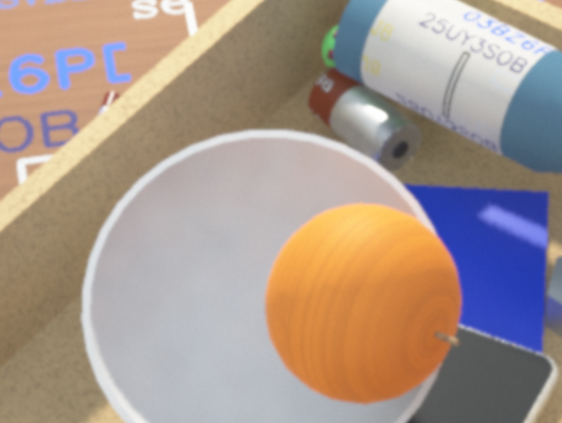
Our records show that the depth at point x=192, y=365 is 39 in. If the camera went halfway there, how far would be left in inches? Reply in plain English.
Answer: That would be 19.5 in.
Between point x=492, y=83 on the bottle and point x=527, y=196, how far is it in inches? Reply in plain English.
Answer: Measured point to point, point x=492, y=83 on the bottle and point x=527, y=196 are 3.4 in apart.
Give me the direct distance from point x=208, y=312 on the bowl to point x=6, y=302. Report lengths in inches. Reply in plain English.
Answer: Going straight from point x=208, y=312 on the bowl to point x=6, y=302 covers 3.3 in.
